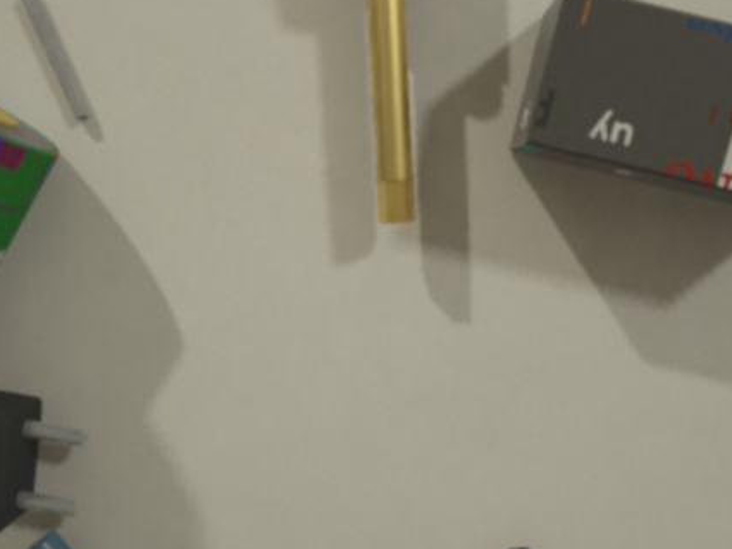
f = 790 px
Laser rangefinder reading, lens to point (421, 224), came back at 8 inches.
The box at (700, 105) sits 6.5 inches from the camera.
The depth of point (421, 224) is 8 inches.
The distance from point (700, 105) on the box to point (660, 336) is 2.5 inches.
